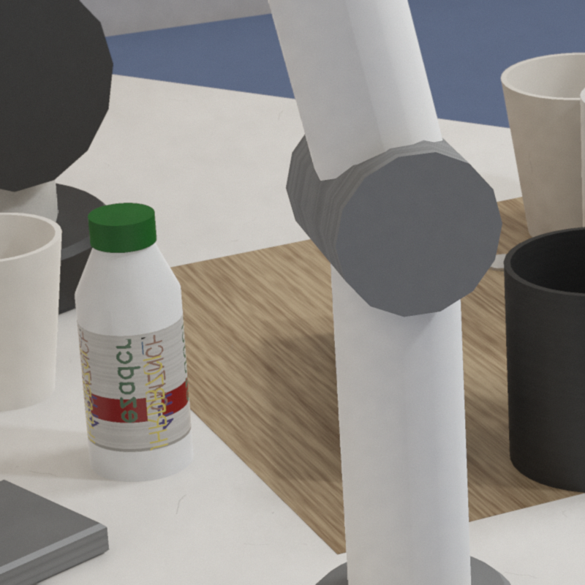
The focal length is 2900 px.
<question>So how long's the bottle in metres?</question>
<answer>0.13 m.</answer>
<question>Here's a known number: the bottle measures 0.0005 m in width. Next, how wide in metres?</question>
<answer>Roughly 0.05 m. The 0.0005 m figure must have the wrong number or unit.</answer>
